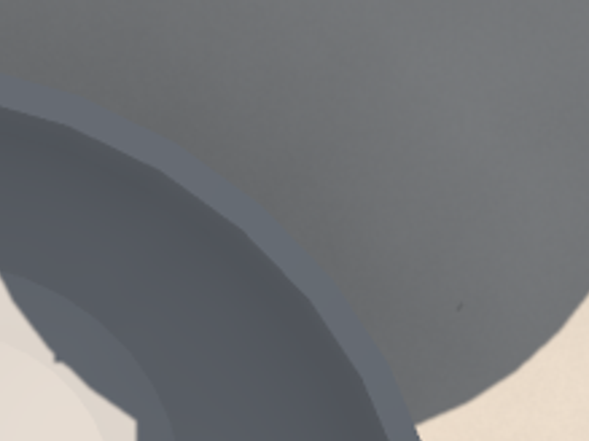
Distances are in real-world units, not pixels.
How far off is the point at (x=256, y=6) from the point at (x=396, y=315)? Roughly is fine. 4 cm
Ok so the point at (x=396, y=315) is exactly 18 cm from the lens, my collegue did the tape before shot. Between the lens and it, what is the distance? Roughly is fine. 18 cm
